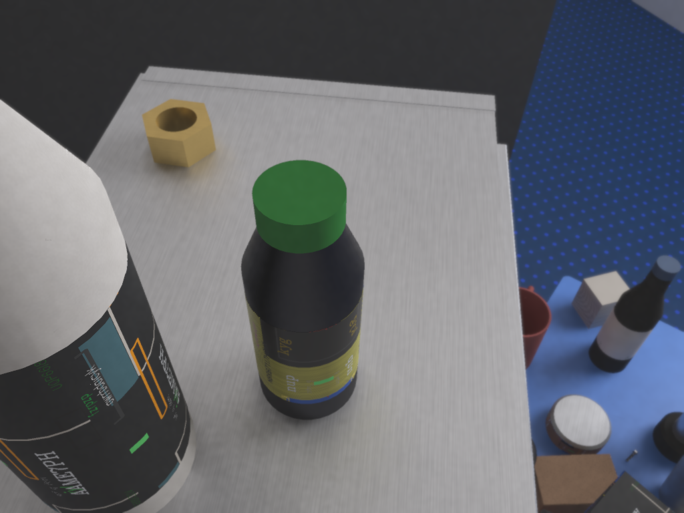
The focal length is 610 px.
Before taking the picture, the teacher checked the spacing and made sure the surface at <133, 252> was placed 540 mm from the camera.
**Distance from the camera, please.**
540 mm

